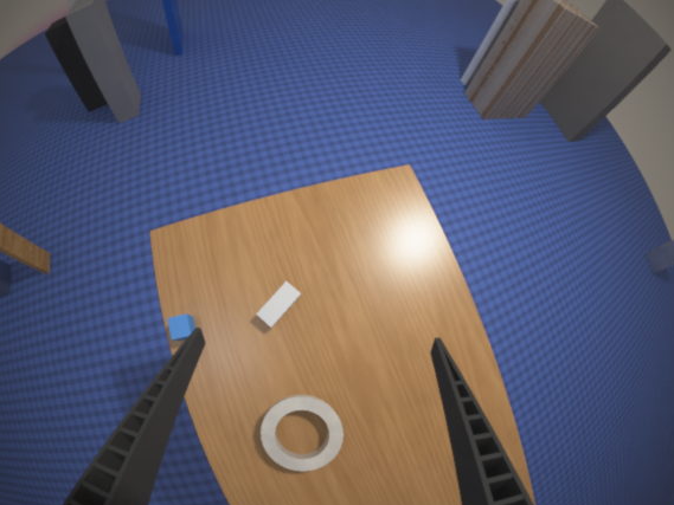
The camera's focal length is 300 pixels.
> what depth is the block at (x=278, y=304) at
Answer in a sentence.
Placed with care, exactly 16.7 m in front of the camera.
I think there's been a mix-up: it looks like 16.7 inches, not 16.7 m.
